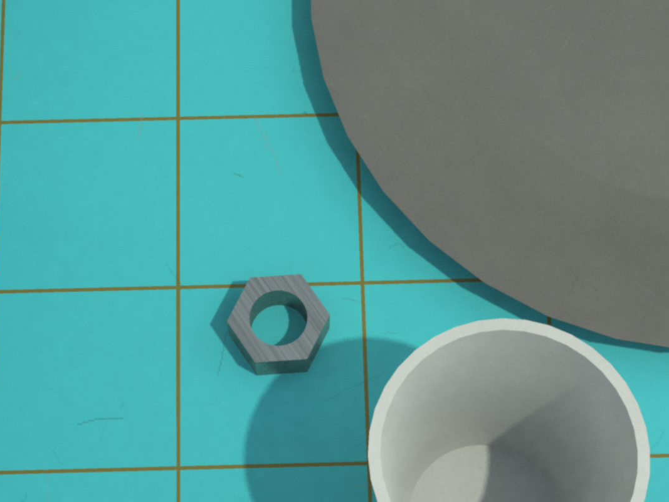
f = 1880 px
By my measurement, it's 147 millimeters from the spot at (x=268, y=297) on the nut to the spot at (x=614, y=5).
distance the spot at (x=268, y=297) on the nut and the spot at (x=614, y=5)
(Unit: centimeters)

14.7 cm

